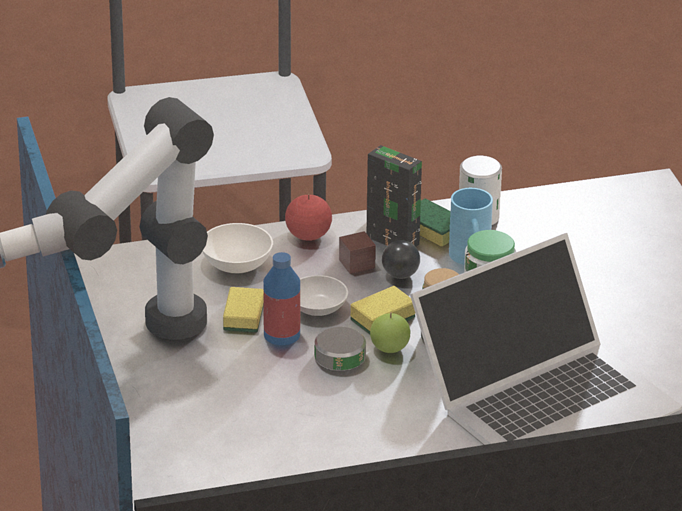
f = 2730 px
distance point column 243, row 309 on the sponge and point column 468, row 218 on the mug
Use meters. 0.43m
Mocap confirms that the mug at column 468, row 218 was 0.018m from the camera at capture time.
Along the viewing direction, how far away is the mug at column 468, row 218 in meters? 0.018m can't be right. It looks like about 4.69m.
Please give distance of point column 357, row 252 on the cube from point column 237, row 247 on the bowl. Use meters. 0.22m
